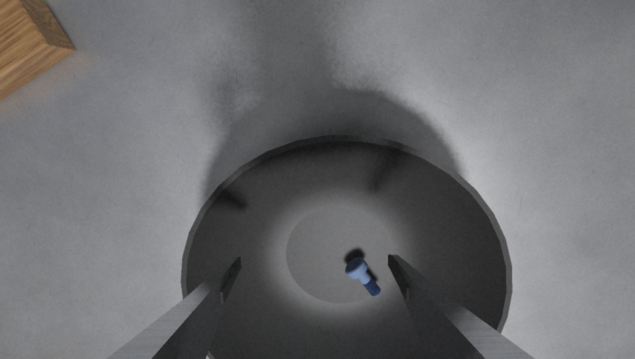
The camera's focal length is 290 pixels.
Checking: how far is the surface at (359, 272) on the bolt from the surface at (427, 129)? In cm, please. Approximately 10.1cm
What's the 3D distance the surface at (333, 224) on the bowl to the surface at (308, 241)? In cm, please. Approximately 2.2cm
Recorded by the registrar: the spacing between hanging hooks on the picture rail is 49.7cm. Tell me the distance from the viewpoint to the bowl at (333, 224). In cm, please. Approximately 19.6cm
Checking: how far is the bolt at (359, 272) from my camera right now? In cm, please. Approximately 18.7cm
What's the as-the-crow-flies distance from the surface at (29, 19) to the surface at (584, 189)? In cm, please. Approximately 34.4cm
